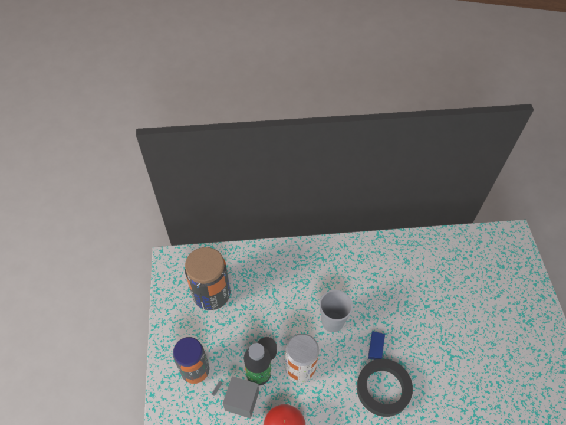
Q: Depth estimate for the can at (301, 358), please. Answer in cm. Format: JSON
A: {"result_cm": 106.8}
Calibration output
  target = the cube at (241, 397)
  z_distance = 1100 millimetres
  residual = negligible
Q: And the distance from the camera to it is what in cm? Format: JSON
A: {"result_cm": 110}
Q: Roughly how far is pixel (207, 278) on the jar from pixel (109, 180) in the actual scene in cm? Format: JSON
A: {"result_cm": 126.4}
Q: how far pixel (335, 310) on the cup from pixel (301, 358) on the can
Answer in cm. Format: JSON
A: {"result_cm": 20.1}
